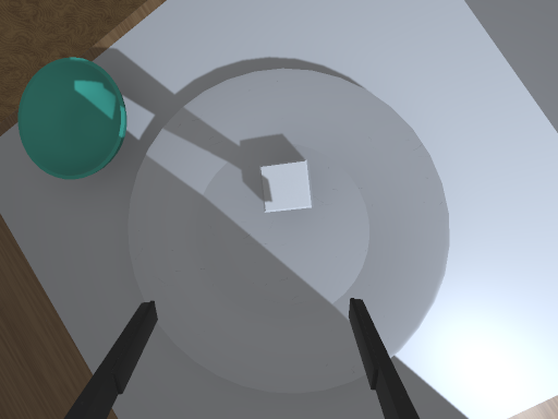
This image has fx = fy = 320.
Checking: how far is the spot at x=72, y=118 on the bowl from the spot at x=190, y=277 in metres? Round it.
Straight line: 0.16 m.
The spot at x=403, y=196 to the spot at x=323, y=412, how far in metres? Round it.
Estimated: 0.17 m.
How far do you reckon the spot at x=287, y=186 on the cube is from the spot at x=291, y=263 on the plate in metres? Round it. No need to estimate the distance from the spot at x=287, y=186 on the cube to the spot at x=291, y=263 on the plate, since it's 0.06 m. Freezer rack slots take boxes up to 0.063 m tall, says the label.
The answer is 0.06 m.
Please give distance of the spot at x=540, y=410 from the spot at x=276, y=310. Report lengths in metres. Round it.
Straight line: 0.18 m.
